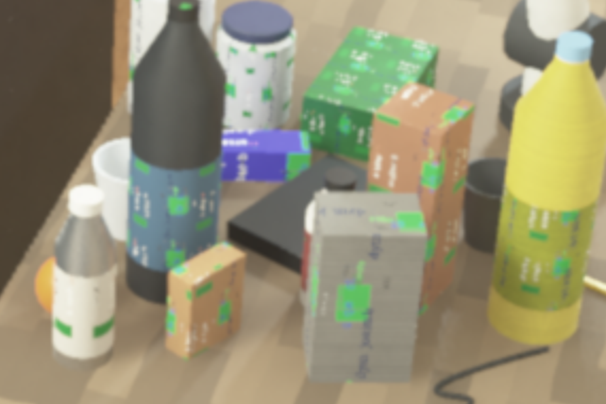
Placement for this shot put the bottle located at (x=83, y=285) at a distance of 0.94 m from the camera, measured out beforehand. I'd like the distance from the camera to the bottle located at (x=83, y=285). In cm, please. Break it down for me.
Distance = 94.0 cm, as given
Answer: 94.0 cm
